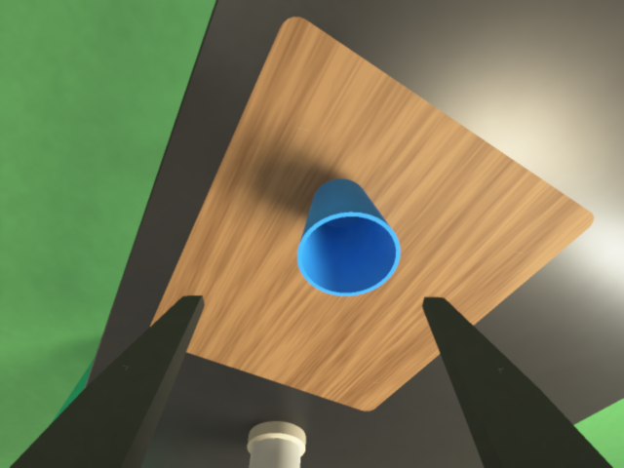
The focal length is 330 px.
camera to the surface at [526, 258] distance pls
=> 33 cm
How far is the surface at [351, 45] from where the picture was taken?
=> 23 cm
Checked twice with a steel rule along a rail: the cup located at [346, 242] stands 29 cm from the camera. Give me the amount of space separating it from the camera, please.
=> 29 cm
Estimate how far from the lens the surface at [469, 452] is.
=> 54 cm
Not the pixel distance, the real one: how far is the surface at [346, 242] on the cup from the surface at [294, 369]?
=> 22 cm
